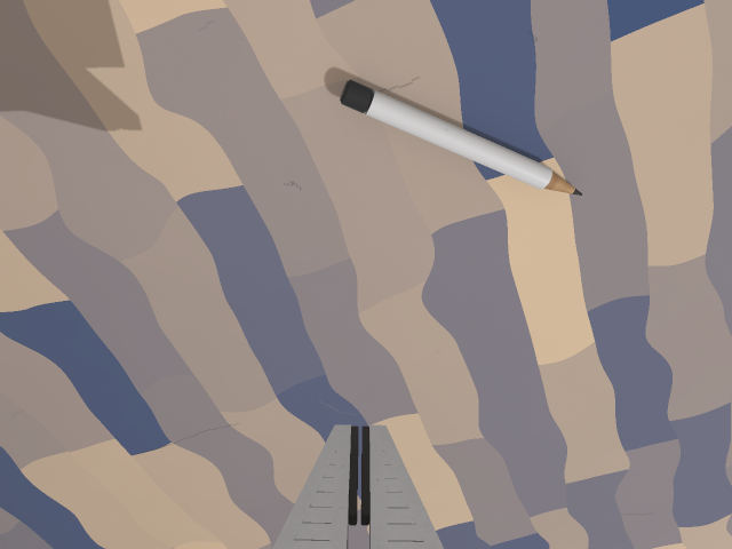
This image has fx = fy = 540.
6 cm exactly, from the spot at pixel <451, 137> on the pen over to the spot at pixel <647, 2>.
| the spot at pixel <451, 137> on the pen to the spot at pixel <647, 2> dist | 6 cm. |
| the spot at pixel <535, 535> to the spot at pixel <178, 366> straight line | 19 cm. |
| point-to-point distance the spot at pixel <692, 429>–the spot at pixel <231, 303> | 20 cm. |
